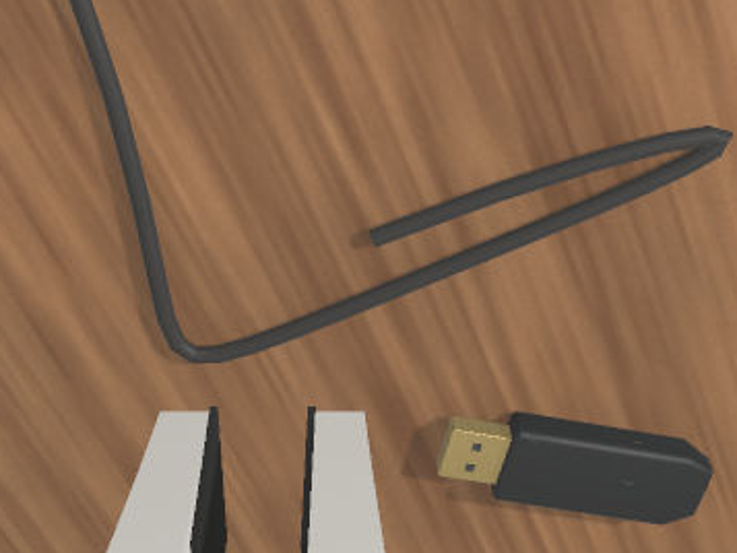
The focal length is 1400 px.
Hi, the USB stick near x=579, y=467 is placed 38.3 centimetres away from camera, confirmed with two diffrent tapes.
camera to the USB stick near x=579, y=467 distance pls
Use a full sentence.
In camera coordinates, the USB stick near x=579, y=467 has a depth of 38.3 centimetres.

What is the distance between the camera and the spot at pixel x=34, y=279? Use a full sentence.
Relative to the camera, the spot at pixel x=34, y=279 sits at a depth of 35.8 centimetres.

